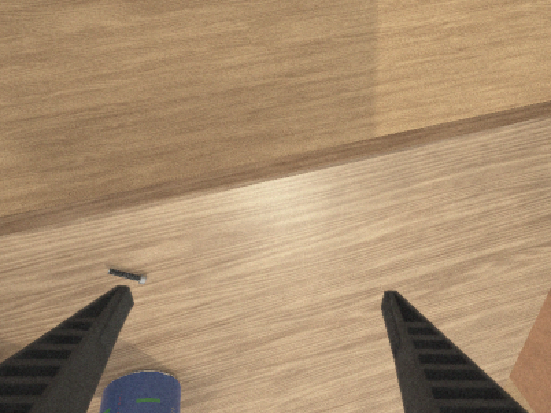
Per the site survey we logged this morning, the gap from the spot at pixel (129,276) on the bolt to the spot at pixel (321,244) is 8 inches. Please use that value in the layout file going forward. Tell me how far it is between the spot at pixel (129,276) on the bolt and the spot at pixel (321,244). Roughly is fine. 8 inches
